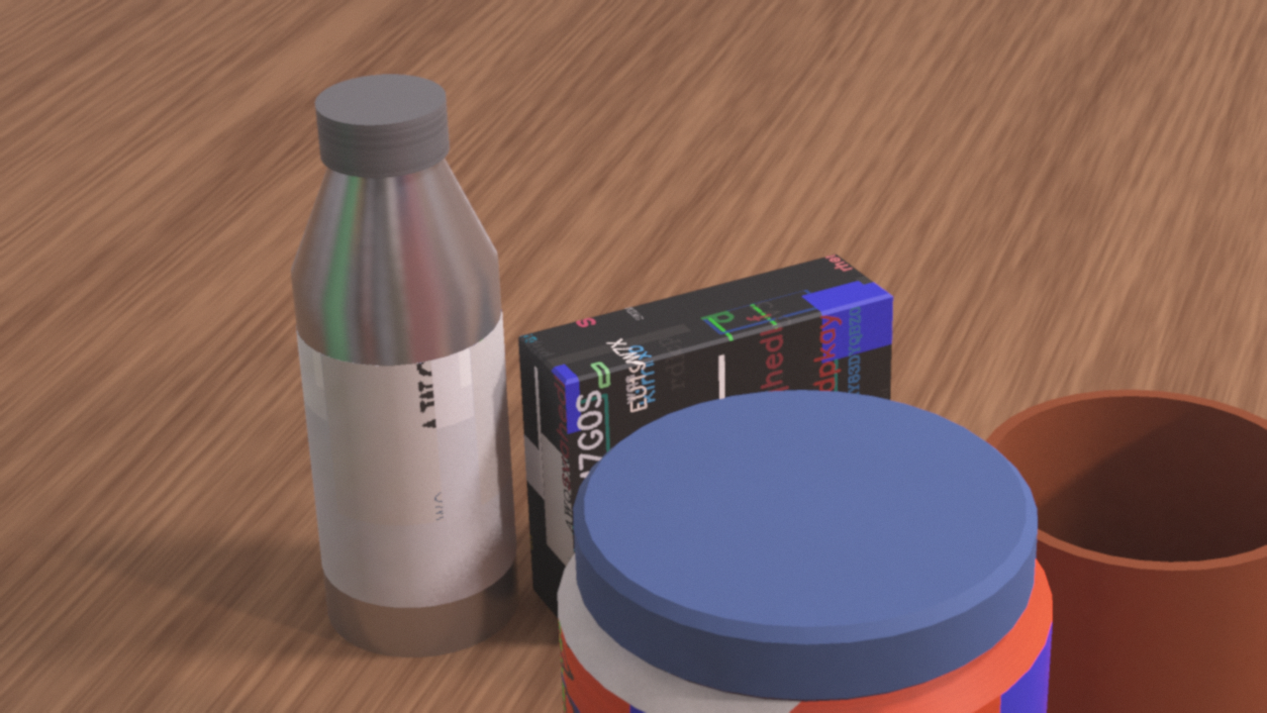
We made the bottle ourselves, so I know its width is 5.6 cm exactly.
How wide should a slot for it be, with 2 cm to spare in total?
7.6 cm

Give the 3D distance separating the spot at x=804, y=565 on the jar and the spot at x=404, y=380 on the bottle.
about 20.9 cm

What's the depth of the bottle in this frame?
about 65.3 cm

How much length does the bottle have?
about 16.8 cm

